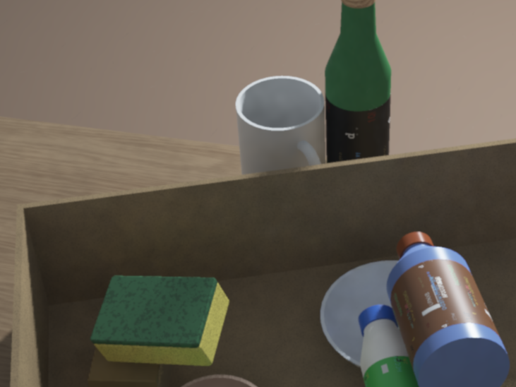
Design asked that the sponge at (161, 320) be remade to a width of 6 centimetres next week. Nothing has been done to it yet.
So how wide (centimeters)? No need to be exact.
7 centimetres

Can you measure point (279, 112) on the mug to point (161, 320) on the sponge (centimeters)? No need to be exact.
30 centimetres

